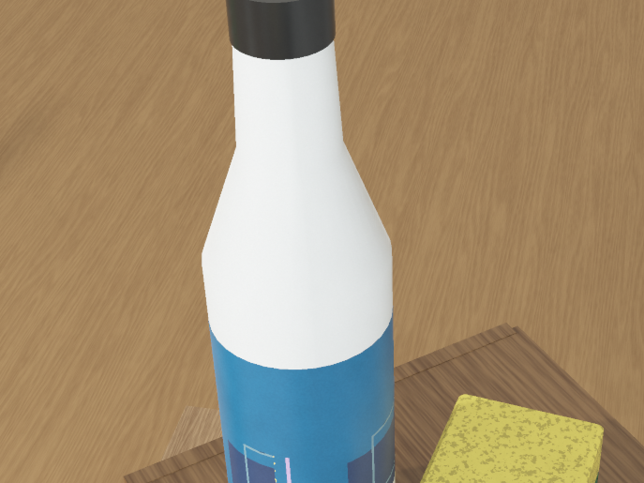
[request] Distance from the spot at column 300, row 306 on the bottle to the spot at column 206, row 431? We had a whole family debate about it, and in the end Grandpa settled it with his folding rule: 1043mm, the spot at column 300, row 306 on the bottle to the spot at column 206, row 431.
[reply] 1043mm
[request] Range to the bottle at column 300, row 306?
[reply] about 387mm
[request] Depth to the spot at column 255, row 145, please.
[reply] about 374mm
